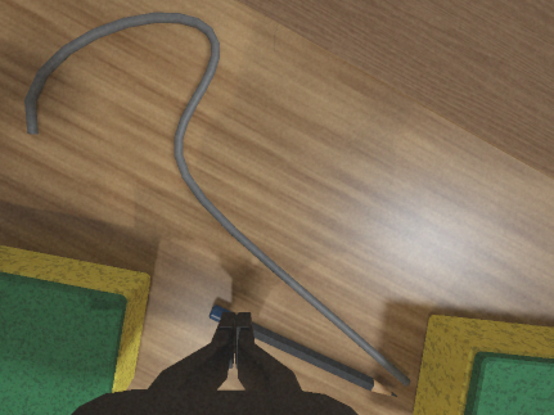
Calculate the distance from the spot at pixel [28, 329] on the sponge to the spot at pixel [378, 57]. ~876 mm
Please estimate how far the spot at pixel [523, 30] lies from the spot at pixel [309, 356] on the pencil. About 1051 mm.
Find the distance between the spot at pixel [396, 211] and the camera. Estimated at 156 mm.
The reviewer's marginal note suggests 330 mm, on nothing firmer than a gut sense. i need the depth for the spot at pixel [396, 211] I'd say 156 mm.
